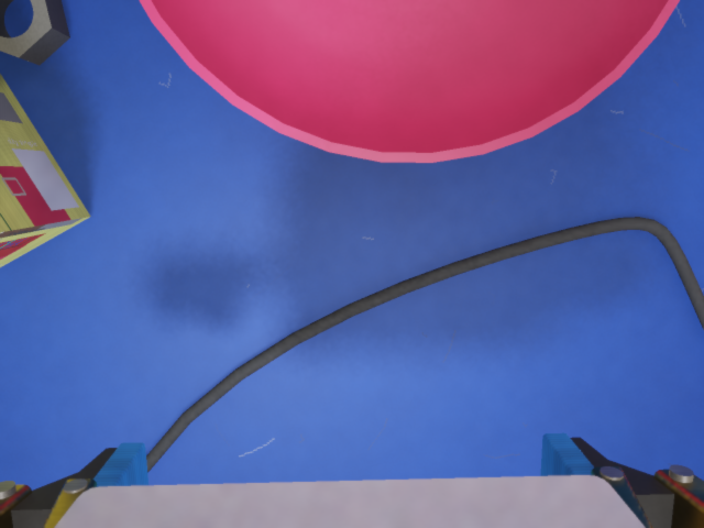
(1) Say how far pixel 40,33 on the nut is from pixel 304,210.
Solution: Around 104 millimeters
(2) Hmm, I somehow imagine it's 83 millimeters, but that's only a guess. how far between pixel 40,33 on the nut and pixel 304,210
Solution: Around 104 millimeters
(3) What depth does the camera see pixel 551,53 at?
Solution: Around 184 millimeters
